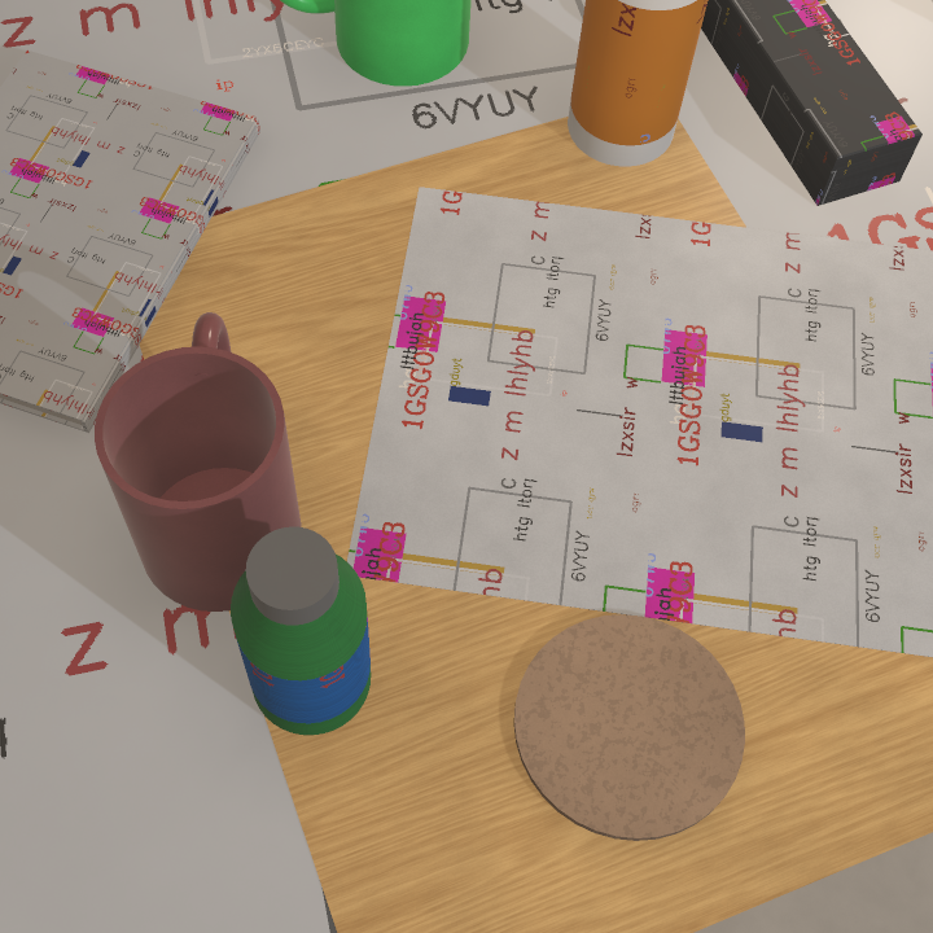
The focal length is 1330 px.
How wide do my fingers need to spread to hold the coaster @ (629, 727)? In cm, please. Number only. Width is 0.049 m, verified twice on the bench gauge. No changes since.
4.9

